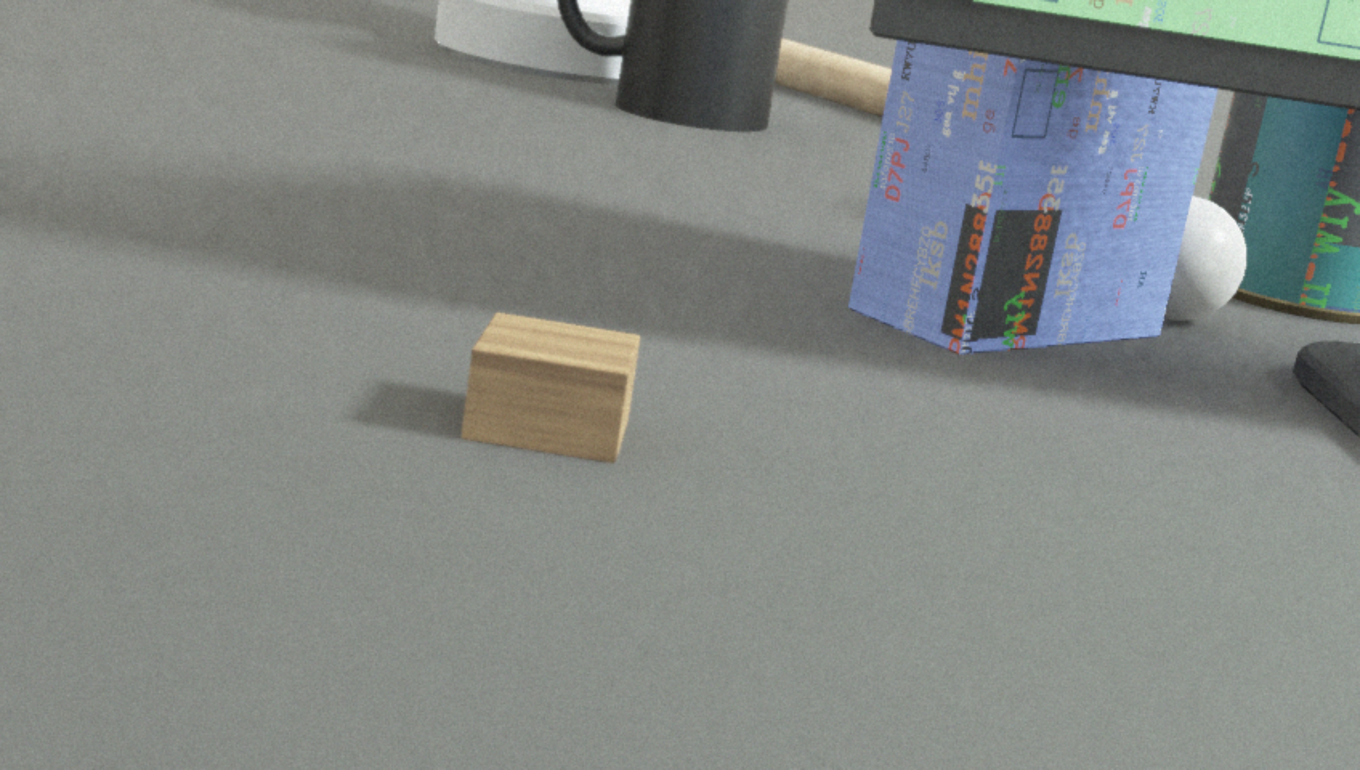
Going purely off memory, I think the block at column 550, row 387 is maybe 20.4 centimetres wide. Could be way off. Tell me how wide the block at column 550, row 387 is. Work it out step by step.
Depth ≈ 36.2 cm
Edge pixels: (469, 374), (629, 400)
Size in pixels = √((629 - 469)² + (400 - 374)²) = 162 px
Focal length ≈ 1790 px
True size = depth × size in pixels / focal length = 36.2 × 162 / 1790 = 3.3 cm
